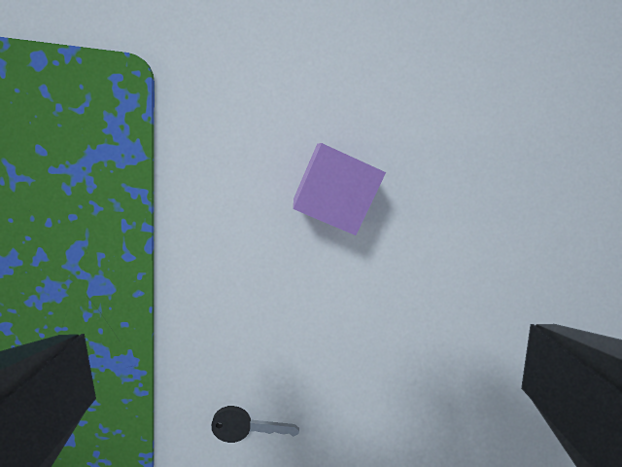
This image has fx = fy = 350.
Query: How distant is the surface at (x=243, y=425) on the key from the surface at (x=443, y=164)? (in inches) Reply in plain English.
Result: Between the surface at (x=243, y=425) on the key and the surface at (x=443, y=164), the distance is 7.1 inches.
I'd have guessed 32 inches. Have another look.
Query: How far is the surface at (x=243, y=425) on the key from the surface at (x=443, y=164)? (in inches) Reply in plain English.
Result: The direct distance between the surface at (x=243, y=425) on the key and the surface at (x=443, y=164) works out to 7.1 inches.
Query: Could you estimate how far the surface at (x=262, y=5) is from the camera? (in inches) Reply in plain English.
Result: The surface at (x=262, y=5) is at a depth of 6.1 inches.
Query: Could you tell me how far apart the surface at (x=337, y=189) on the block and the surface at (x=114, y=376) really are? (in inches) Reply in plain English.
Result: As the crow flies, the surface at (x=337, y=189) on the block to the surface at (x=114, y=376) is 6.3 inches.
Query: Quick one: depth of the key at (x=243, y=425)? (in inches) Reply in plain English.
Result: The distance from the camera to the key at (x=243, y=425) is 8 inches.
